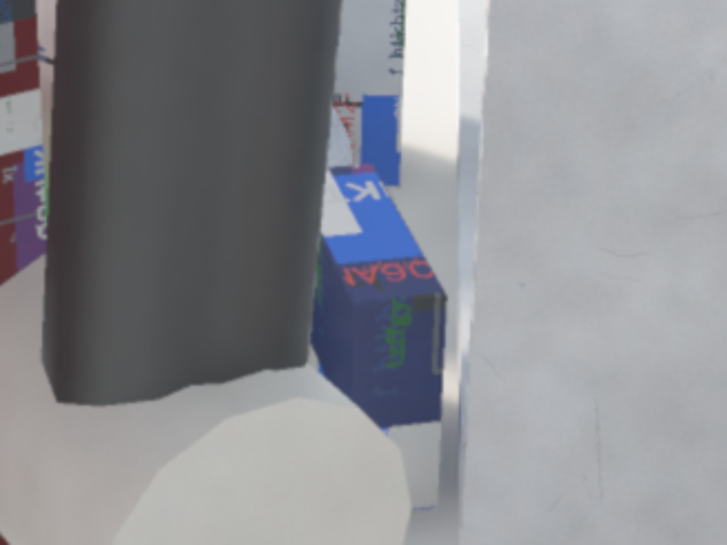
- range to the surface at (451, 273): 83.8cm
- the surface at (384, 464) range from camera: 47.7cm
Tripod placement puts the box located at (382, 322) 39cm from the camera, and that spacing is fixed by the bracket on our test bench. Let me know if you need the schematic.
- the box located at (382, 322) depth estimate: 39cm
